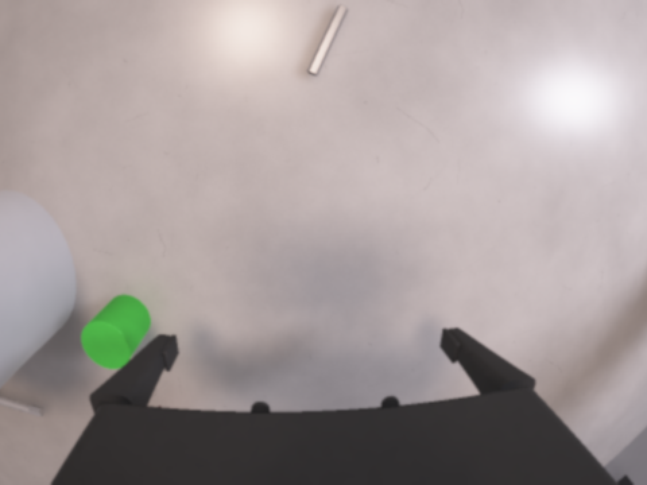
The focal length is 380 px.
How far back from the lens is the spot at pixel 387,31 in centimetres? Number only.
15.4
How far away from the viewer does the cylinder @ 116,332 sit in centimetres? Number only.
14.7
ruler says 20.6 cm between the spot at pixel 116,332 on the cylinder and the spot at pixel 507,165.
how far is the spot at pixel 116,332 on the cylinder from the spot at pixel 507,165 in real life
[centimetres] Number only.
20.6
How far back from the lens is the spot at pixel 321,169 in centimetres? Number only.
16.9
